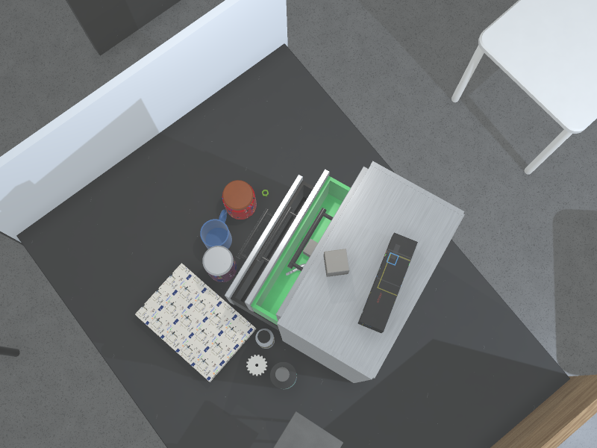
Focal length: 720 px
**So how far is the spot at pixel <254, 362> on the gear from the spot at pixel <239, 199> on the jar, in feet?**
1.3 feet.

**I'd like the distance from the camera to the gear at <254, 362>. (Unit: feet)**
5.8 feet.

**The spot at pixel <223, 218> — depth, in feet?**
6 feet.

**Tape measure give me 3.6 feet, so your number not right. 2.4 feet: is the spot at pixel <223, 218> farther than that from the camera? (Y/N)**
Y.

